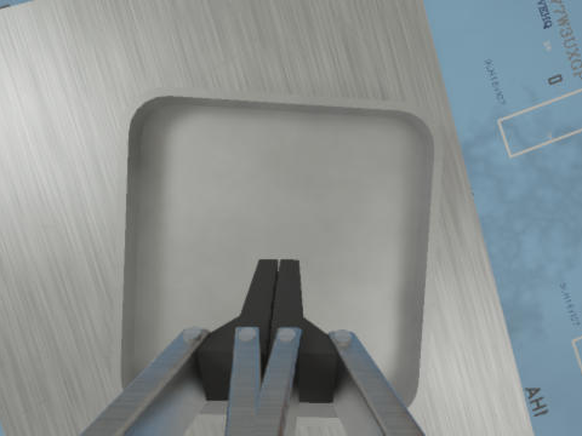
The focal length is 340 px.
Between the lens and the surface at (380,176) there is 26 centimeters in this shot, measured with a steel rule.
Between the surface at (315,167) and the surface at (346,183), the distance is 2.6 centimeters.
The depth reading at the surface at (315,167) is 25.9 centimeters.
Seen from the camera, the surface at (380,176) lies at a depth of 26 centimeters.
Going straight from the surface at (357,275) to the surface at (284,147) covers 11.2 centimeters.
